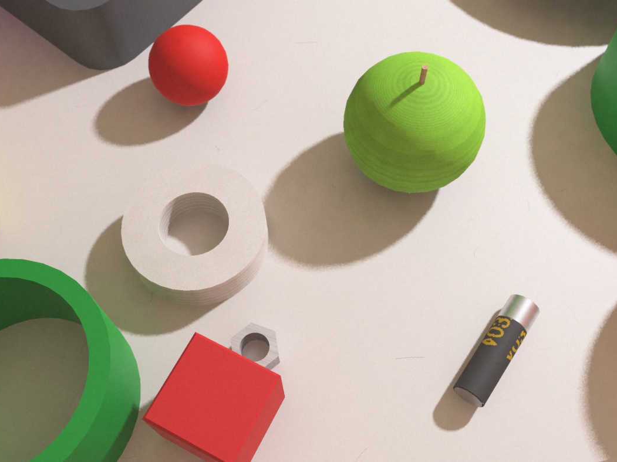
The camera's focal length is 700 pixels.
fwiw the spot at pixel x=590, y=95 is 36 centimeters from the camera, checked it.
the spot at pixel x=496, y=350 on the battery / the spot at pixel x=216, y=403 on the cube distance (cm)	11.6
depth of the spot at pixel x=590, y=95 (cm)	36
